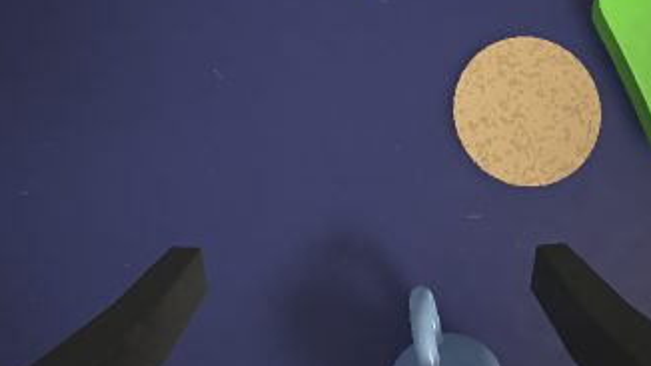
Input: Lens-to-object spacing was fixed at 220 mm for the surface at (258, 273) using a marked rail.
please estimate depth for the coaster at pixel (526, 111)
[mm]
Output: 189mm
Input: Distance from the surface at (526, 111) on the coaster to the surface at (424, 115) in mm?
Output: 46mm
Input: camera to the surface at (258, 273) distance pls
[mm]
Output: 220mm
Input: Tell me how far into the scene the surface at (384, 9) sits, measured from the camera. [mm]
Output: 212mm
